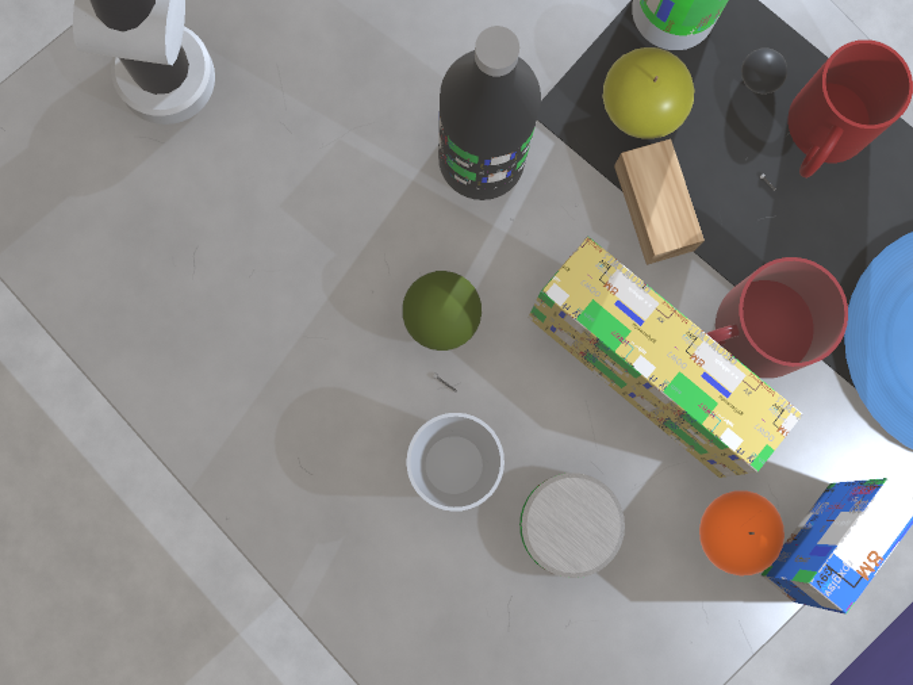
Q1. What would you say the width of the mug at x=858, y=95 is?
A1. About 7.2 centimetres.

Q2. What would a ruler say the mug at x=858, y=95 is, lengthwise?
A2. I make the mug at x=858, y=95 about 12.1 centimetres.

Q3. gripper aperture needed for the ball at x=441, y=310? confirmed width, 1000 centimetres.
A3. I think there's been a mix-up: it looks like 6.4 centimetres, not 1000 centimetres.

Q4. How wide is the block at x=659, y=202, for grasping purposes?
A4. I'd put it at 5.3 centimetres.

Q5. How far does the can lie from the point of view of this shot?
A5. 118.7 centimetres, roughly.

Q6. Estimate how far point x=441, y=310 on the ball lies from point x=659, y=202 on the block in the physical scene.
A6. Around 20.7 centimetres.

